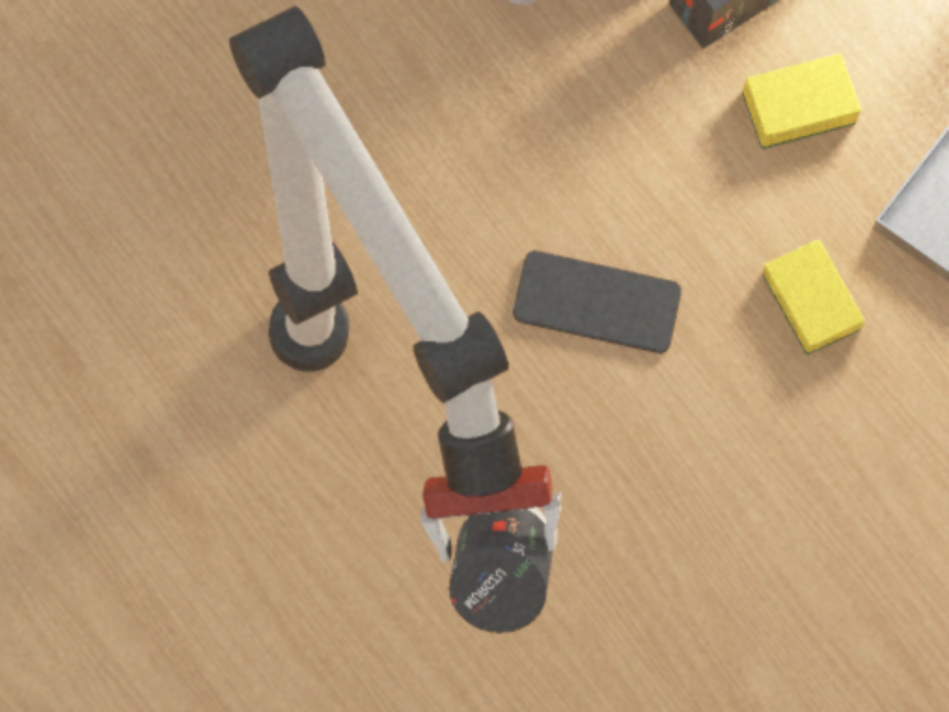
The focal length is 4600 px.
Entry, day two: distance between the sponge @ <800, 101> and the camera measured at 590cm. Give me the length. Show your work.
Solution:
Depth: about 590.0 cm (from the question)
Edge pixels: (749, 114), (852, 87)
Size in the image = sqrt((852 - 749)^2 + (114 - 87)^2) = 106 px
Real size = depth * size in the image / focal length = 590.0 * 106 / 4600 = 13.6 cm
